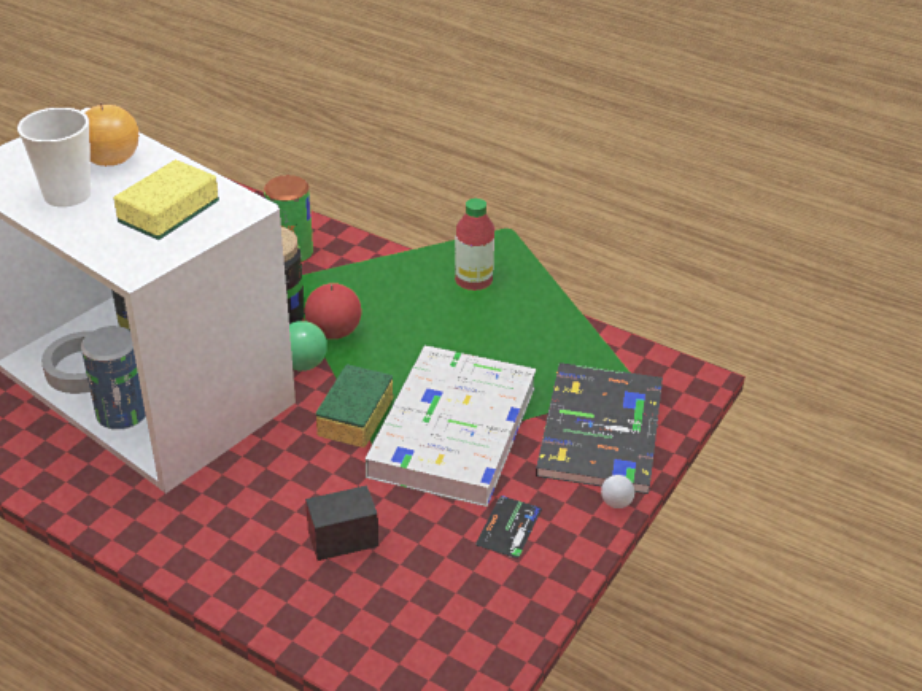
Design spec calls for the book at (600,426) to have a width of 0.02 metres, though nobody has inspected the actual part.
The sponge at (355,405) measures 0.07 metres across.
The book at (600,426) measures 0.14 metres across.
